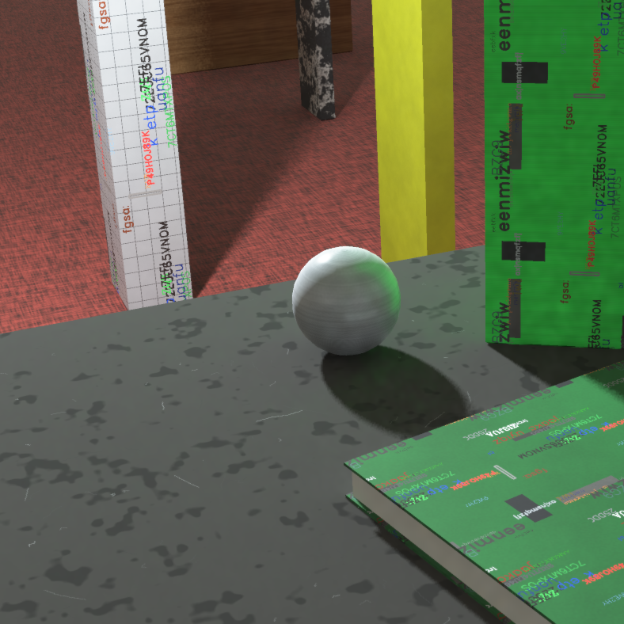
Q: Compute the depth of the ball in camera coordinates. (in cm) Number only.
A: 49.5
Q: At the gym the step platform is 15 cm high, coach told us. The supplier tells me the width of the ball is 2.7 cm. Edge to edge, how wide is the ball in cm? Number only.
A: 2.7
